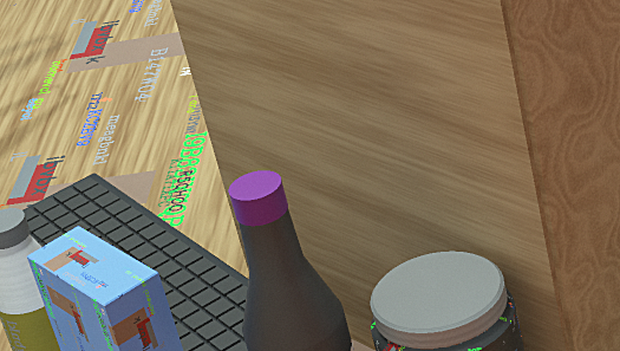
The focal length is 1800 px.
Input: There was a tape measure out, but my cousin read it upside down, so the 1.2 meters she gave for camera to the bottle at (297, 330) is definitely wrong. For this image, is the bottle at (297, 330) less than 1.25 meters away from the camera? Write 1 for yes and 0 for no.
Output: 1
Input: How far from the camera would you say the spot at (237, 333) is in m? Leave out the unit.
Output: 1.26
